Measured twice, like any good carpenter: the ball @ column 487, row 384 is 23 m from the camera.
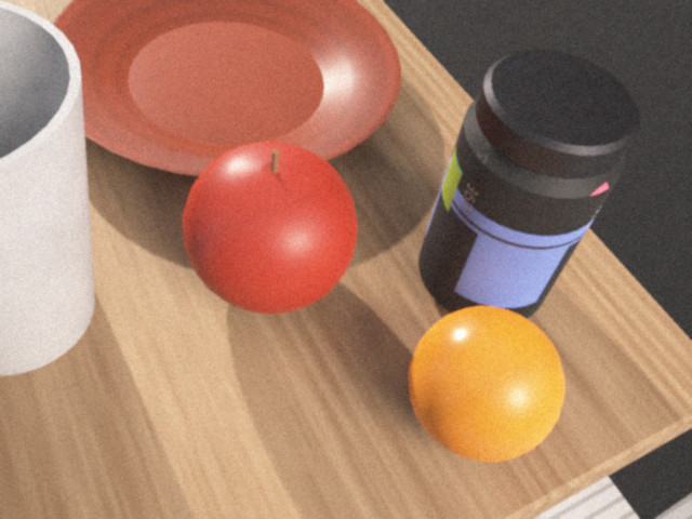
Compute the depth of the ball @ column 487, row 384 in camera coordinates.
I think there's been a mix-up: it looks like 23.2 cm, not 23 m.

